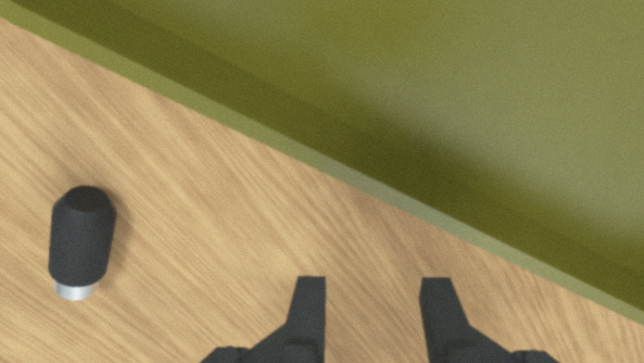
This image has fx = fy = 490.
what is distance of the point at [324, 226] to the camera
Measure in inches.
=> Approx. 8 inches.
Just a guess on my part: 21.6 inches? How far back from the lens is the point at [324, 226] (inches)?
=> Approx. 8 inches.
